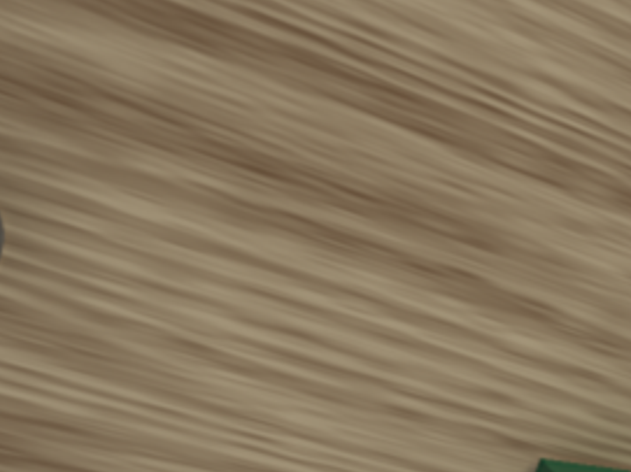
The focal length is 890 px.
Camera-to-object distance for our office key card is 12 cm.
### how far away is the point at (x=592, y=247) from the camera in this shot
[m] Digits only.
0.224

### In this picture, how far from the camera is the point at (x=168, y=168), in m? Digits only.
0.191

